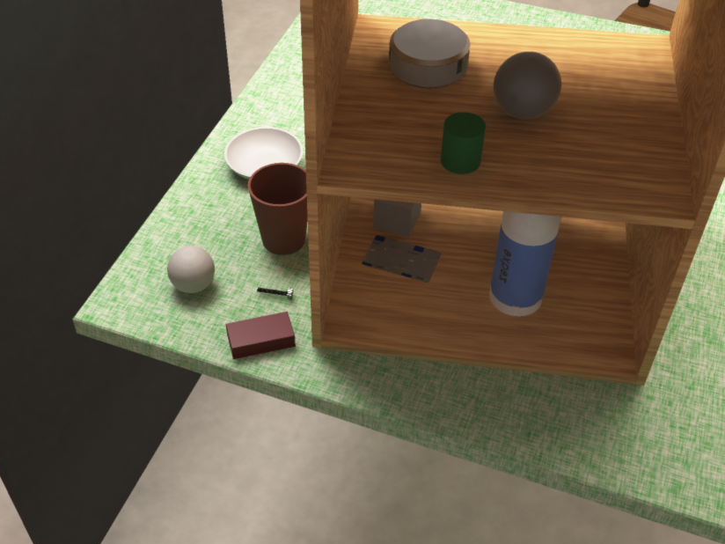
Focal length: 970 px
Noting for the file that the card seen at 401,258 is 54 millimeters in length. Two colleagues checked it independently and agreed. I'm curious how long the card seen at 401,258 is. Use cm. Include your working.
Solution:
Physical size = 5.4 cm (your figure)
Answer: 5.4 cm
